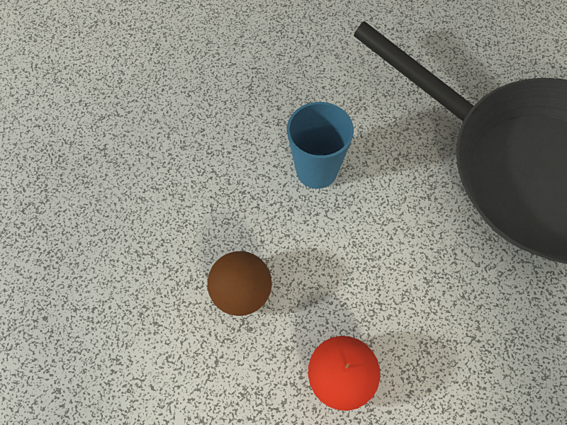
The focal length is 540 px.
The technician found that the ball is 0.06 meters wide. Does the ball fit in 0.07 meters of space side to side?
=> yes
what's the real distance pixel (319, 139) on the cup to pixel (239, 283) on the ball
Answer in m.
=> It comes to 0.2 meters.
